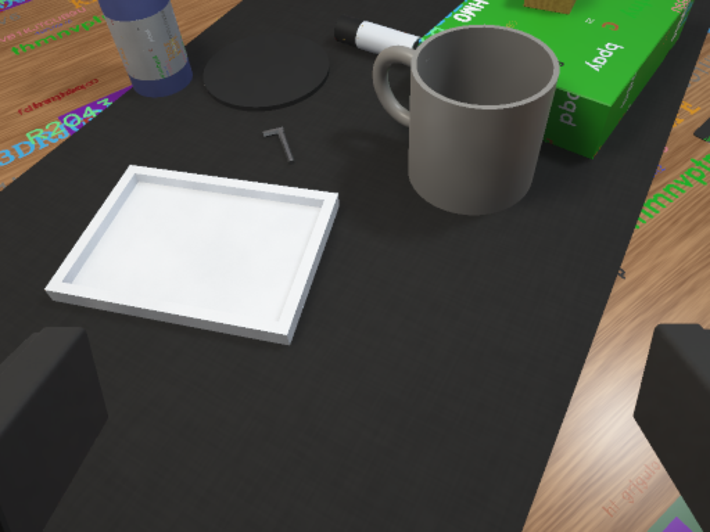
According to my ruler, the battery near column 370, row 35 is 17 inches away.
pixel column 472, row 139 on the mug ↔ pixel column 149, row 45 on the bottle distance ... 9.3 inches
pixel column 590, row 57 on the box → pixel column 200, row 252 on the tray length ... 10.3 inches
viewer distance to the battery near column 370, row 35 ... 17 inches
